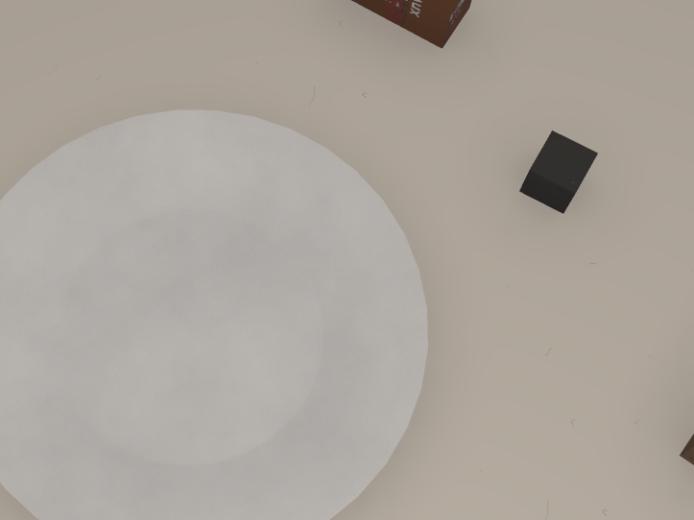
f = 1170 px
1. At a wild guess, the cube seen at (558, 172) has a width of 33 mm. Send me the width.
Something like 24 mm.
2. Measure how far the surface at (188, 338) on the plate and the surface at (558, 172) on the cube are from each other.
Roughly 192 mm in a straight line.
